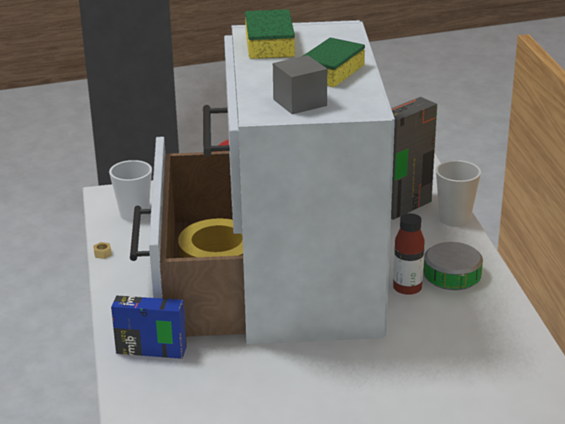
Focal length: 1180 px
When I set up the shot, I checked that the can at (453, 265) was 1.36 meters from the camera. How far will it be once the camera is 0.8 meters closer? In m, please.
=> 0.56 meters
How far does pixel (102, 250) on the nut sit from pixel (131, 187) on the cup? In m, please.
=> 0.1 meters
